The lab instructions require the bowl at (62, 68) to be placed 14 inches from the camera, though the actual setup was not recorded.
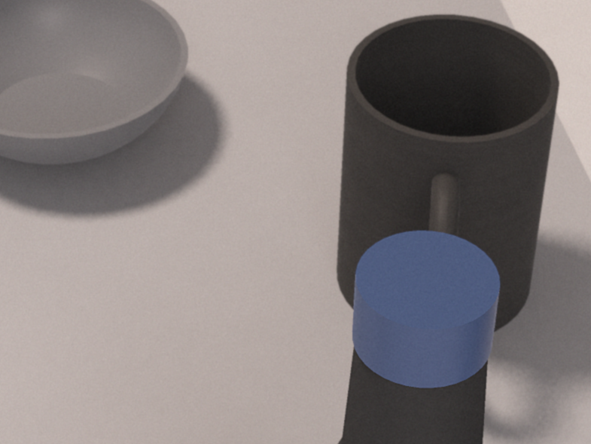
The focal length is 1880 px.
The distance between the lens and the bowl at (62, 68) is 32 inches.
